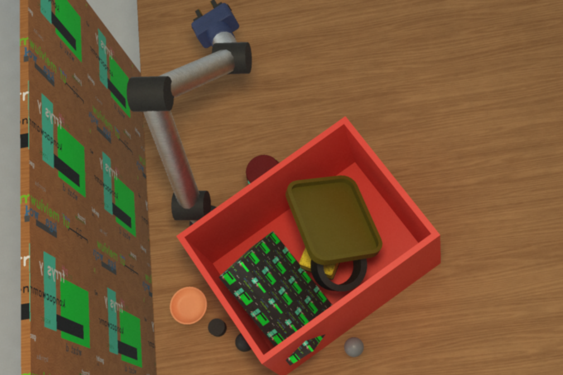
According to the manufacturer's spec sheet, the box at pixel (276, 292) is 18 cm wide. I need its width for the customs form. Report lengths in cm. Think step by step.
Physical span = 18.0 cm, as given
There's nothing to calculate: the width is 18.0 cm.
